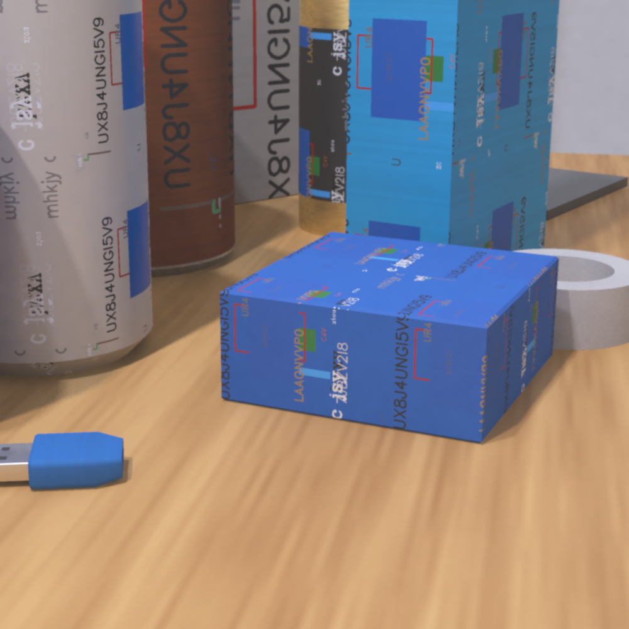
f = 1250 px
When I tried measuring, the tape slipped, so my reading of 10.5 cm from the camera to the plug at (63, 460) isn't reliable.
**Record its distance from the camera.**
28.4 cm

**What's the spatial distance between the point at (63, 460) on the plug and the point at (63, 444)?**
0.9 cm

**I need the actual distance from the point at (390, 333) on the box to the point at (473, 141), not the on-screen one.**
12.1 cm

